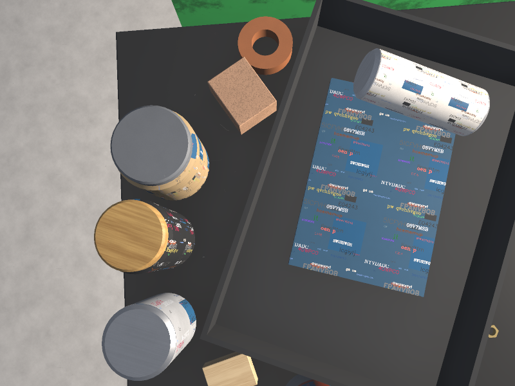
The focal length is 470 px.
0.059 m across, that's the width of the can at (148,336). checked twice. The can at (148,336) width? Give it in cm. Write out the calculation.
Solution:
Actual size ≈ 5.9 cm (as stated)
There's nothing to calculate: the width is 5.9 cm.
